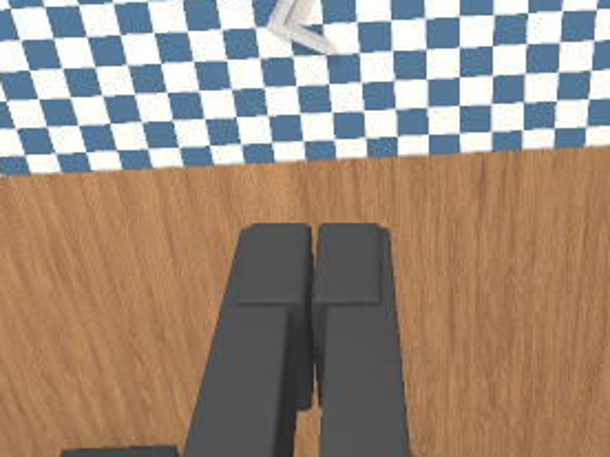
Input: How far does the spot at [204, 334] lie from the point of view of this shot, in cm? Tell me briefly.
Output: About 125.1 cm.
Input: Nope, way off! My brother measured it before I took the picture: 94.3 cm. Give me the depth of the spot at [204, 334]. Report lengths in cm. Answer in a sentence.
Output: It's 94.3 cm, as stated.
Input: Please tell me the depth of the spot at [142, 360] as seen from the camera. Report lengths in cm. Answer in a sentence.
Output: That's 97.3 cm.
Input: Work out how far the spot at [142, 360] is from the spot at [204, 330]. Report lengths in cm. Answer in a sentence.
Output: It comes to 8.5 cm.
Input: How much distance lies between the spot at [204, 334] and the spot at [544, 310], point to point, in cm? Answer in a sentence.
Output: I get 35.6 cm.
